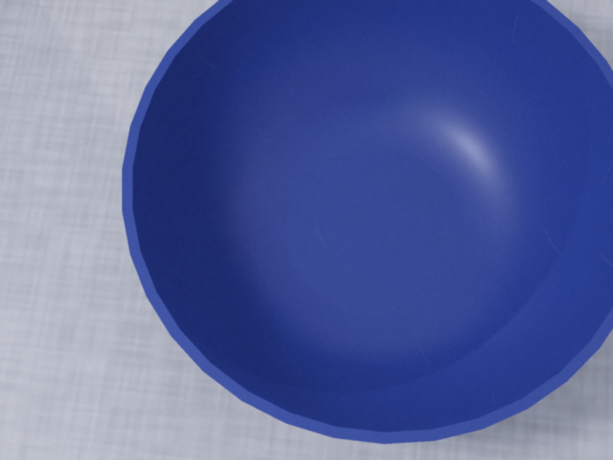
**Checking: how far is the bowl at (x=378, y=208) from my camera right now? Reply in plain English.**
The bowl at (x=378, y=208) sits 314 mm from the camera.

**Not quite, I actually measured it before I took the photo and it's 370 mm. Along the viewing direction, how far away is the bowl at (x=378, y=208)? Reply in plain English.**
The bowl at (x=378, y=208) has a depth from the camera of 370 mm.

